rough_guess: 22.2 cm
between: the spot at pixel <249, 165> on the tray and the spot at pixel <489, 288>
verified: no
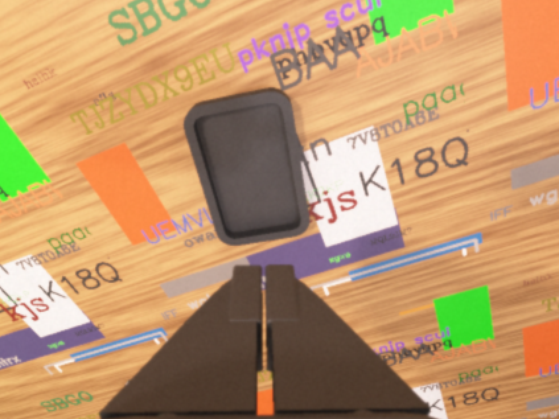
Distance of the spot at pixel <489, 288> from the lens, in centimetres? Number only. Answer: 28.2
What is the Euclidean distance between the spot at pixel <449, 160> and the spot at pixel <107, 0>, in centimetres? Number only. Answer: 20.6
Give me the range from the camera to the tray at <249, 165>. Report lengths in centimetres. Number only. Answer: 23
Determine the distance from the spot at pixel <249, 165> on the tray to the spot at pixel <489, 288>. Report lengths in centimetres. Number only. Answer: 20.1
